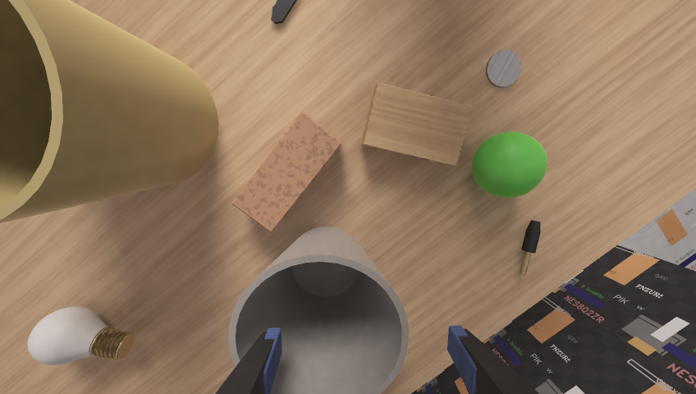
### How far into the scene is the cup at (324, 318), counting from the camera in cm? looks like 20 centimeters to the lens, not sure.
18.1

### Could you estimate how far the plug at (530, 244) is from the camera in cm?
19.6

